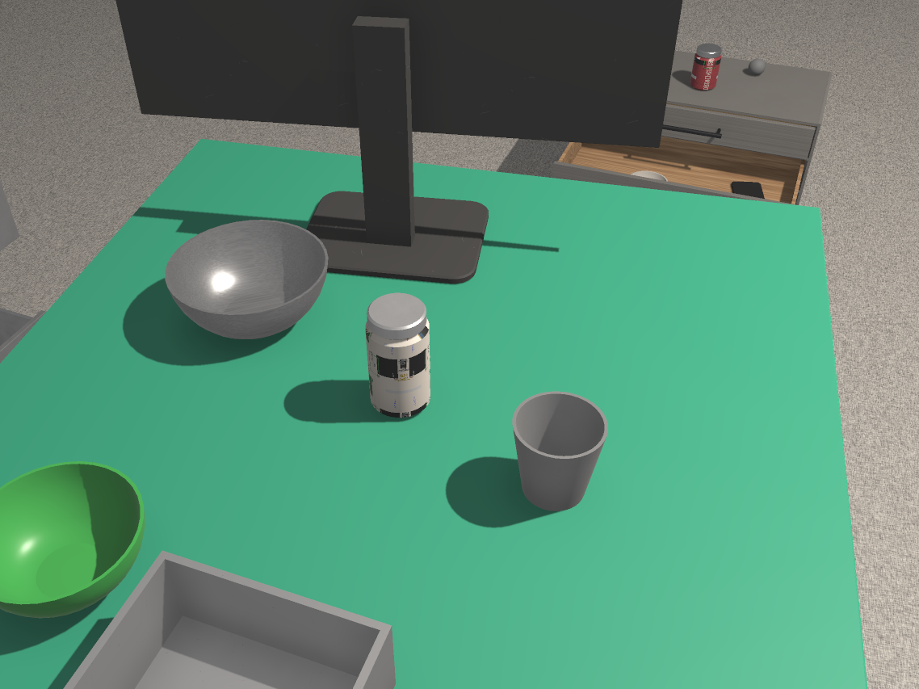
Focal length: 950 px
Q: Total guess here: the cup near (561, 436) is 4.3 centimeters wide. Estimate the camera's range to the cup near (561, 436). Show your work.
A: True size ≈ 7.9 cm
Edge pixels: (513, 434), (594, 465)
Size in pixels = √((594 - 513)² + (465 - 434)²) = 87 px
Distance = focal length · true size / size in pixels = 950 · 7.9 / 87 = 86.3 cm
